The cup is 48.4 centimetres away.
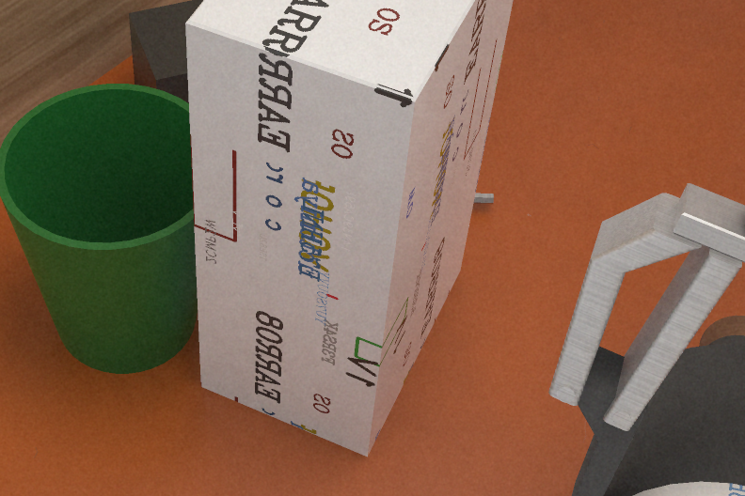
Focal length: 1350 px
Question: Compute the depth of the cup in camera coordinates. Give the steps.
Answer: Depth = 48.4 cm (from the question)
So the depth is 48.4 cm.
